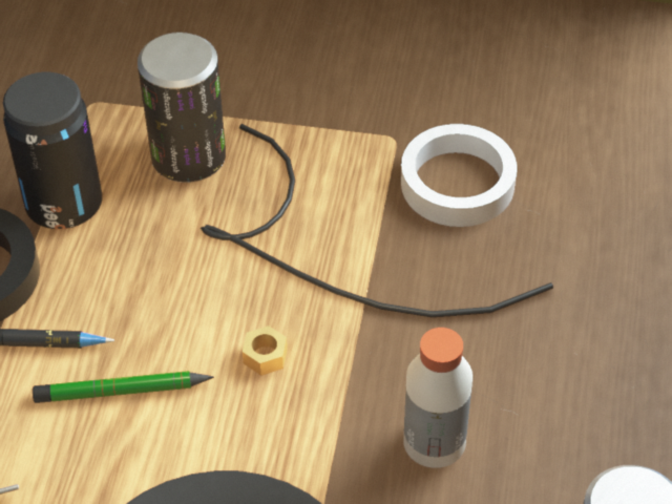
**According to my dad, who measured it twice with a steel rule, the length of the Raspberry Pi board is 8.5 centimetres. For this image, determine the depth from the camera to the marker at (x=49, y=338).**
122.6 centimetres

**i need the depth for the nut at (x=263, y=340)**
122.8 centimetres

